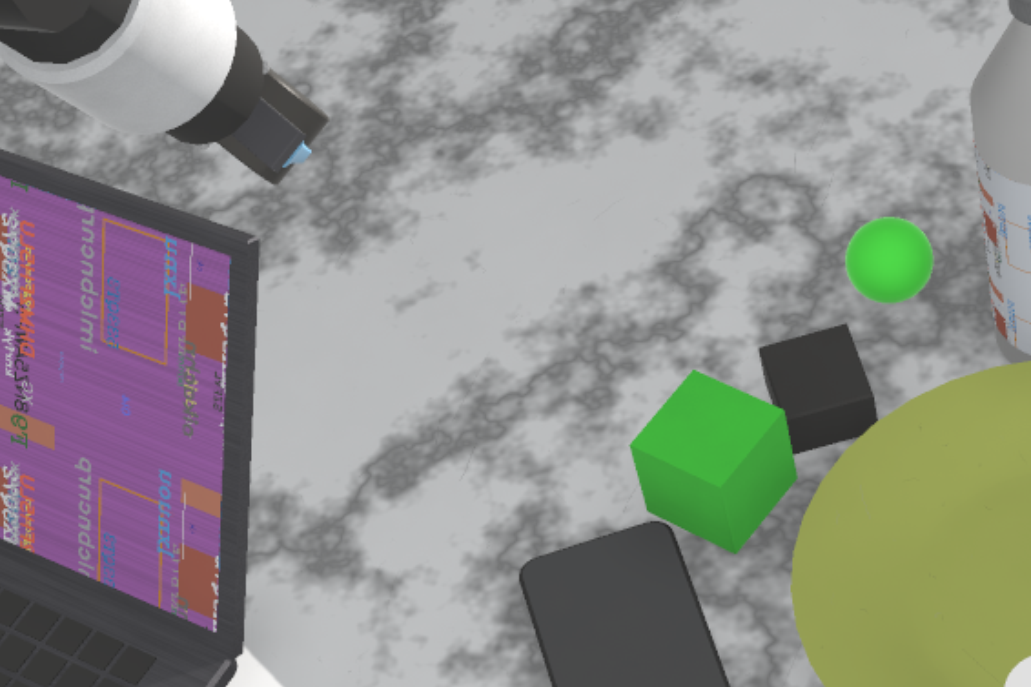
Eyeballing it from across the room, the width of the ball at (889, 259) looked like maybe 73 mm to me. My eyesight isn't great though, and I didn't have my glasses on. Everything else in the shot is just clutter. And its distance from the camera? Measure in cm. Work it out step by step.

Physical size: about 3.8 cm
Edges: (846, 260), (931, 260)
Size in pixels = 931 - 846 = 85 px
Focal length: about 2790 px
Distance from the camera = focal length * physical size / size in pixels = 2790 * 3.8 / 85 = 124.7 cm
